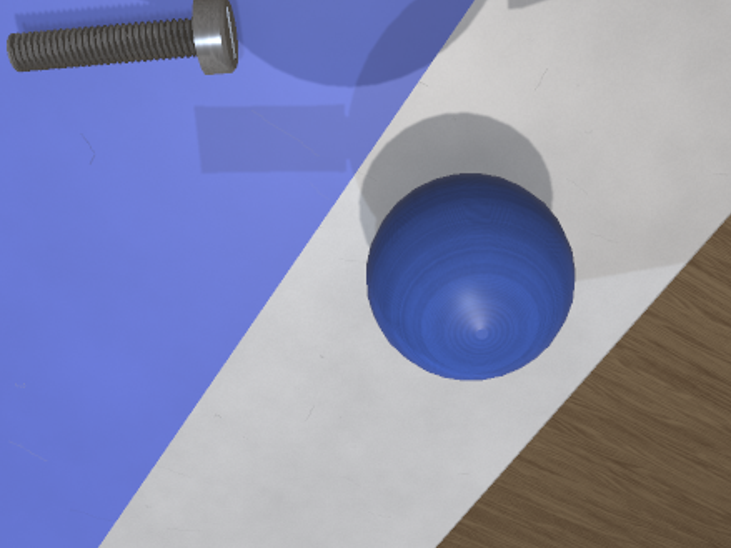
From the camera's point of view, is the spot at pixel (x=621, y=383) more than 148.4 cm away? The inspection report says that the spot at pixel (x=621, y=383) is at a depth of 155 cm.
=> yep
